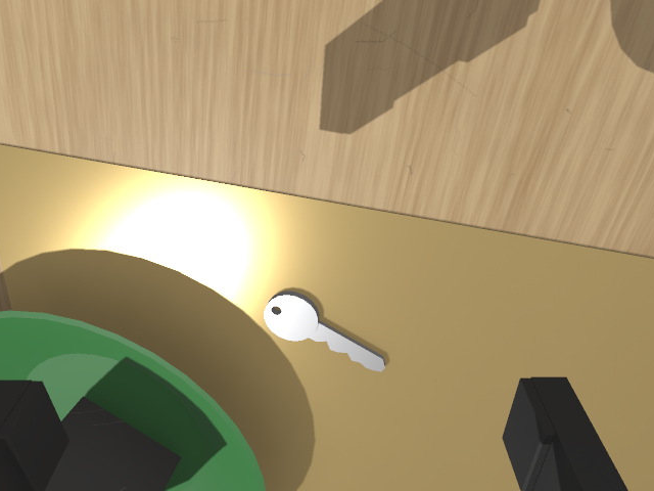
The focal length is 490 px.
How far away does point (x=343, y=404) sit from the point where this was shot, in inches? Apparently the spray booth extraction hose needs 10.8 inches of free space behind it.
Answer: 8.2
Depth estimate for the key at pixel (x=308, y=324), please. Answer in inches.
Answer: 7.5
